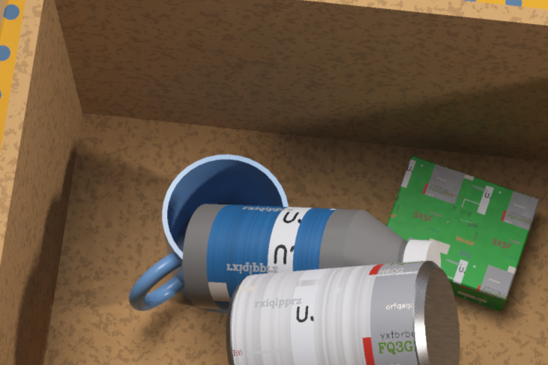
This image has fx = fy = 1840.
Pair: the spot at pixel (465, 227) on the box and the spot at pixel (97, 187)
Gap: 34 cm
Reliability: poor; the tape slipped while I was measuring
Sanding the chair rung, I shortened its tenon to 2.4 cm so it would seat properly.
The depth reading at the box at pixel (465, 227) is 118.1 cm.
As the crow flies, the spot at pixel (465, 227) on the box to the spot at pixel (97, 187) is 24.4 cm.
